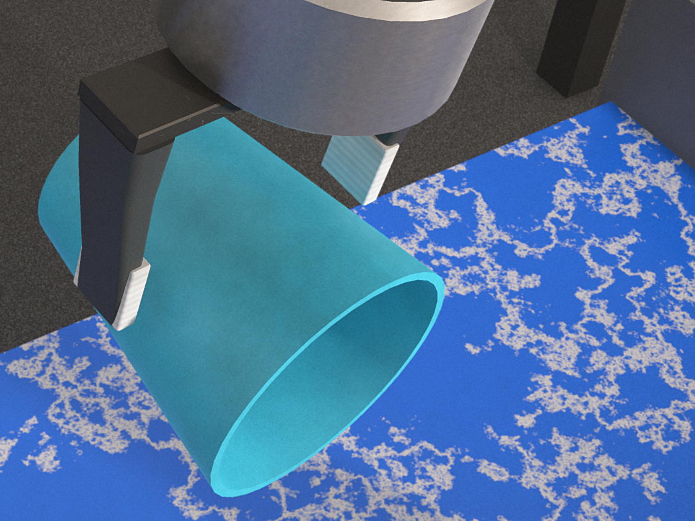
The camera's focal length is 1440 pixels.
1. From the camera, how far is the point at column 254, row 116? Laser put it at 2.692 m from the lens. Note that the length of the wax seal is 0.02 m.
Depth: 2.692 m.
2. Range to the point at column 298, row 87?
0.442 m.
